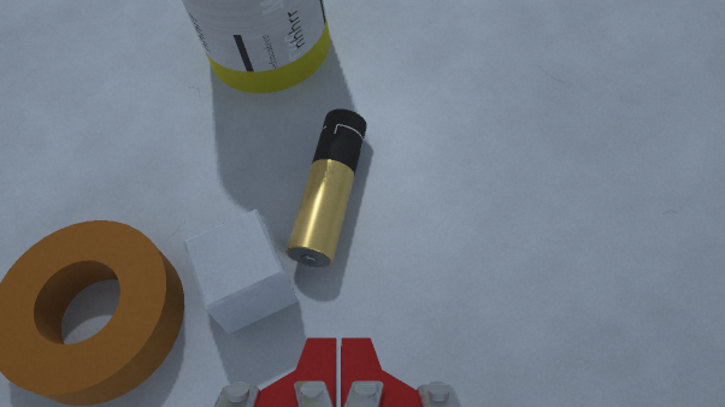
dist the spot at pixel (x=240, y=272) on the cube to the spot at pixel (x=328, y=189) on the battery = 2 inches
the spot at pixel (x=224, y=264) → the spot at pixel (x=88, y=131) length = 5 inches
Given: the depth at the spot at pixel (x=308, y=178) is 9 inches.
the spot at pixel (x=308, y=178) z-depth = 9 inches
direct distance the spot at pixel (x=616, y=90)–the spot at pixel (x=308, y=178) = 5 inches
